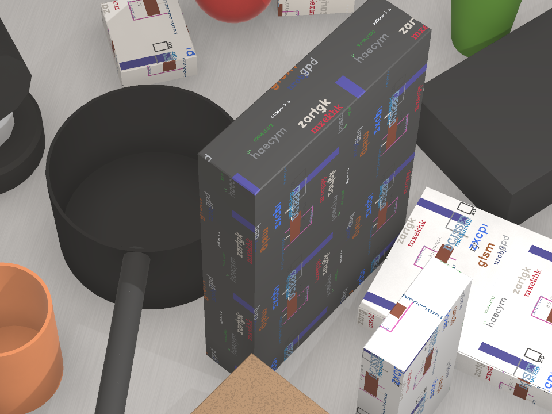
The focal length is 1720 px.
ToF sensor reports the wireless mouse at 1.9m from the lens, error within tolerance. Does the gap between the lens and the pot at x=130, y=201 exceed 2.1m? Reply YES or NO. NO.
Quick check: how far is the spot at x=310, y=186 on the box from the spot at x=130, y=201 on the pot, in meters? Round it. 0.3
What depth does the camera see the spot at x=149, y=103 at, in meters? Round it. 1.5
